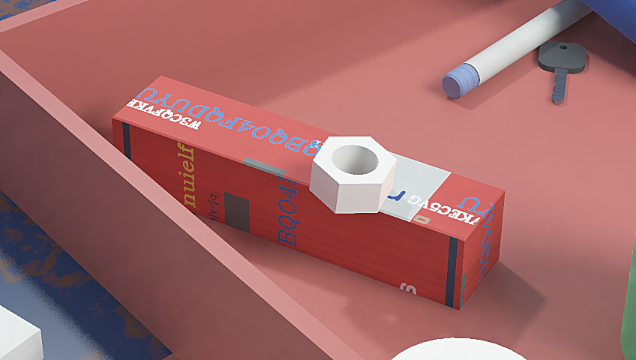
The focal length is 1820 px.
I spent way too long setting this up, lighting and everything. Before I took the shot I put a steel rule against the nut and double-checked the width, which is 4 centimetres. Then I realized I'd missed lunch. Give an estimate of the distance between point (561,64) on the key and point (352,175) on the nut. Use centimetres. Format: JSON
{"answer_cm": 23.8}

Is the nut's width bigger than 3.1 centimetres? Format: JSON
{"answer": true}

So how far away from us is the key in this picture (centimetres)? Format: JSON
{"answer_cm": 106.1}

